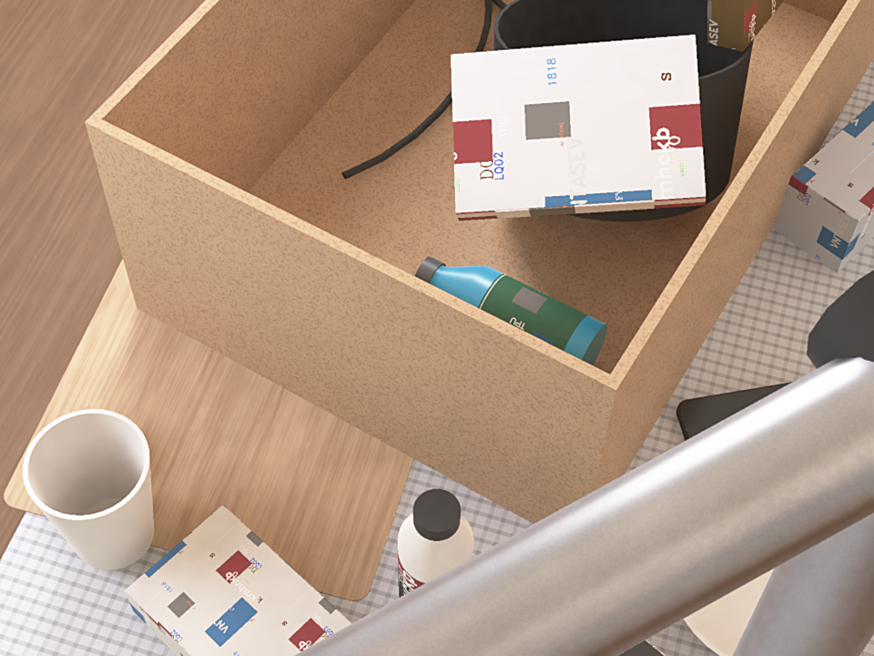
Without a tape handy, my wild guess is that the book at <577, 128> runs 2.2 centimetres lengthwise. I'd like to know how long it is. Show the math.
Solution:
Distance ≈ 101.3 cm
Endpoints: (453, 136), (700, 119)
Size in the image = √((700 - 453)² + (136 - 119)²) = 248 px
Focal length ≈ 1440 px
Physical size = distance × size in the image / focal length = 101.3 × 248 / 1440 = 17.4 cm
